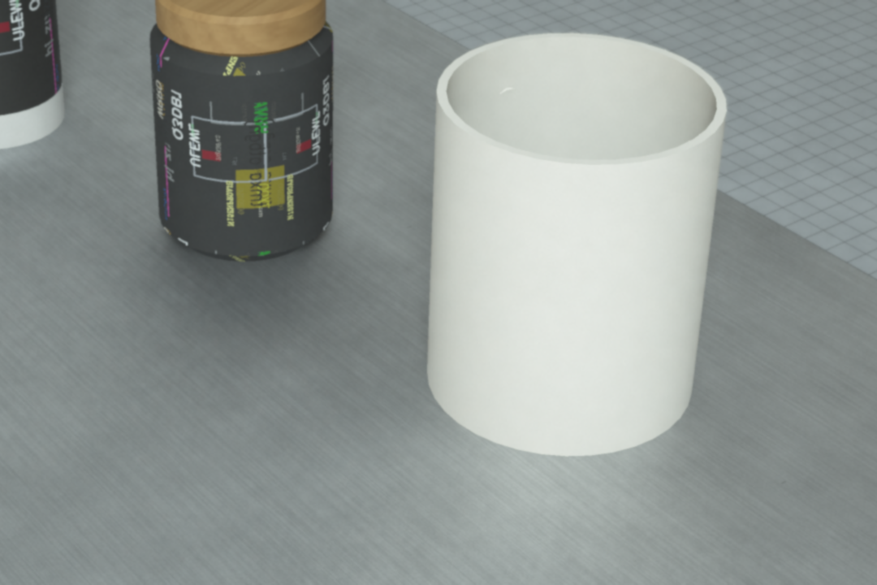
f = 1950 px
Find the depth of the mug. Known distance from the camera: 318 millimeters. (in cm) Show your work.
Distance from the camera ≈ 31.8 cm (as stated)
So the depth is 31.8 cm.
